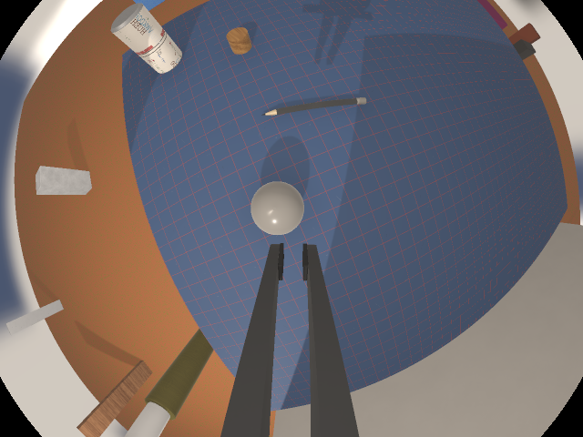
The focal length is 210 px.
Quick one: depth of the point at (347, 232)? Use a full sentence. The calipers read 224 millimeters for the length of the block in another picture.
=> The z-distance from the camera to the point at (347, 232) is 246 millimeters.
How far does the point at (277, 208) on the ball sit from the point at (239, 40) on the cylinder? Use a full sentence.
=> The straight-line distance between the point at (239, 40) on the cylinder and the point at (277, 208) on the ball is 240 millimeters.
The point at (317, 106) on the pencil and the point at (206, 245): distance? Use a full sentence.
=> From the point at (317, 106) on the pencil to the point at (206, 245) it is 227 millimeters.
